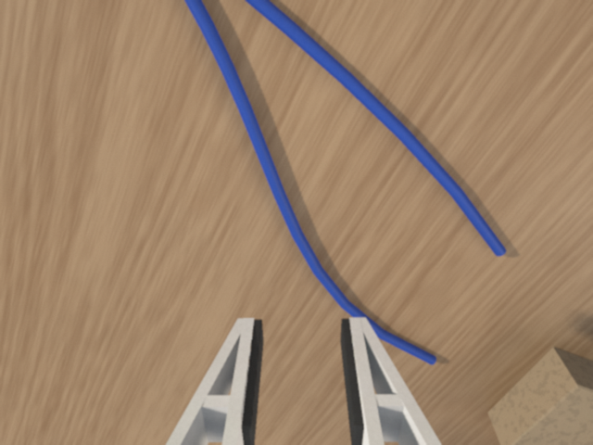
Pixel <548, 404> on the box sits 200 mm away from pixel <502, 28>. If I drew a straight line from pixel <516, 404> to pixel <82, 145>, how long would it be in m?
0.279
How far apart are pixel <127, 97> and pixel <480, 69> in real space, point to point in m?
0.149
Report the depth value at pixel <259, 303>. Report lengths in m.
0.247
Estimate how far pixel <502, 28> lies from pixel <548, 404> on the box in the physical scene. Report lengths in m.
0.2
